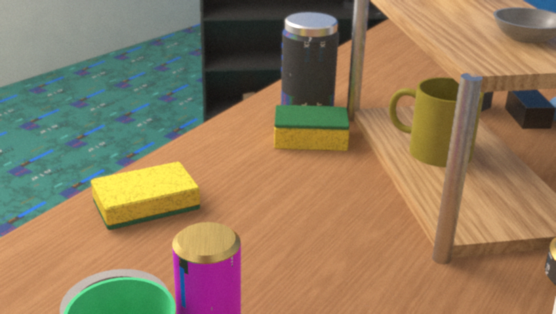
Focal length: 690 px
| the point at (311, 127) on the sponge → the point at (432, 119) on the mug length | 17 cm |
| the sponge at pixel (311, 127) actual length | 10 cm |
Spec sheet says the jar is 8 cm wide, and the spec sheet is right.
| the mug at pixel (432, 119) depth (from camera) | 88 cm |
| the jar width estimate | 8 cm |
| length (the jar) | 14 cm |
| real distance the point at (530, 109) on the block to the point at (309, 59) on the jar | 34 cm |
